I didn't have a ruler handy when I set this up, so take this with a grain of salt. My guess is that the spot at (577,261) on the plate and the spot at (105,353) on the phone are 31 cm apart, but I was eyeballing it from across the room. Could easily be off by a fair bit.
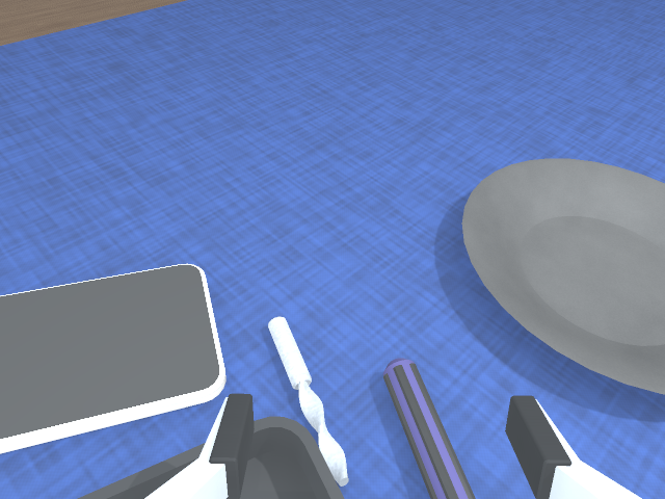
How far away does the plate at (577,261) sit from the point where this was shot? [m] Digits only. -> 0.274
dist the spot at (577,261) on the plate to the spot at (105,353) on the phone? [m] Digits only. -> 0.236
